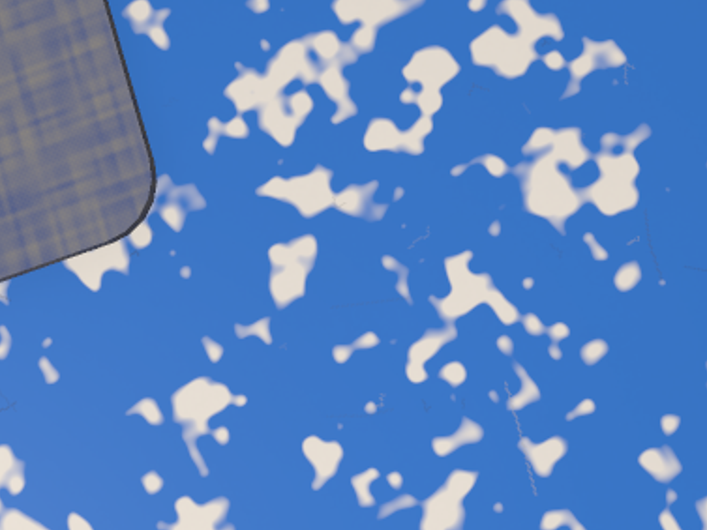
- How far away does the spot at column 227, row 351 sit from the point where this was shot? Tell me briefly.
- Around 15.7 centimetres.
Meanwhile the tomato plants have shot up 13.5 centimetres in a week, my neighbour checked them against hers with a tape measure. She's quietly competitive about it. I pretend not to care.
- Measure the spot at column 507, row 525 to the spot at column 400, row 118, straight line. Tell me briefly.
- Somewhere around 6.1 centimetres.
